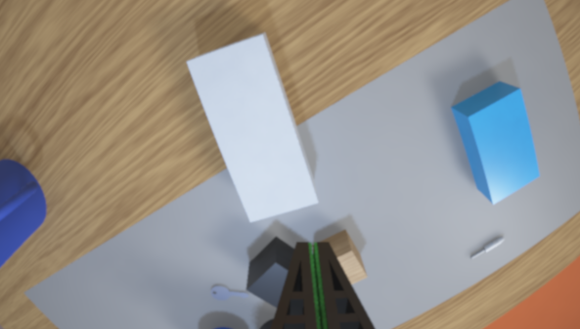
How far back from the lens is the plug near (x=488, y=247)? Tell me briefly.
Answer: Measured from the camera, the plug near (x=488, y=247) is 0.354 m away.
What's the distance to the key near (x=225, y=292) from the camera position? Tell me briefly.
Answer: Measured from the camera, the key near (x=225, y=292) is 0.367 m away.
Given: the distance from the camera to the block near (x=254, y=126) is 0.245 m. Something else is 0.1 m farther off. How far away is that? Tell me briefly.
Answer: Going by the figure you gave, it's 0.345 m.
